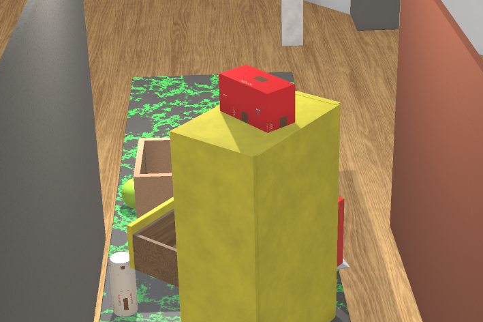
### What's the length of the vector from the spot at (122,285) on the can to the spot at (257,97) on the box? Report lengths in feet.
1.8

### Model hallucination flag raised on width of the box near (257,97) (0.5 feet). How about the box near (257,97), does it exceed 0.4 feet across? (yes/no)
no

